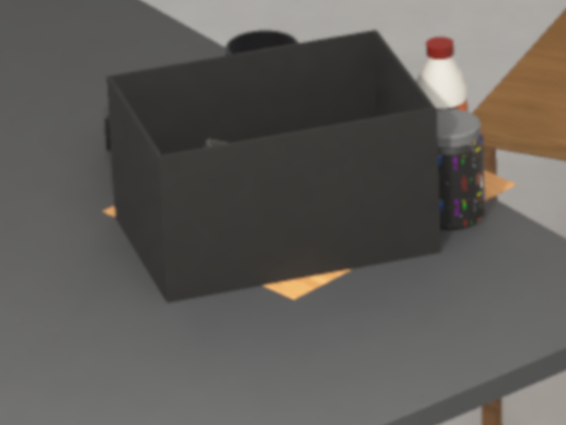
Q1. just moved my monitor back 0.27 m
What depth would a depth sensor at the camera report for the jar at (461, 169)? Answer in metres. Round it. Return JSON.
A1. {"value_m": 5.3}

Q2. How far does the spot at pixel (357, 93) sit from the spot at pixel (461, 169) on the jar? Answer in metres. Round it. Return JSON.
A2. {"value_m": 0.2}

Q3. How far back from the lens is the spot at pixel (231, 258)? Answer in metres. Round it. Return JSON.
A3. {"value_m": 5.2}

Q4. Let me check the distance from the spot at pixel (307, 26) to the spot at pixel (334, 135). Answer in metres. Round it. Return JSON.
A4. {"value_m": 2.7}

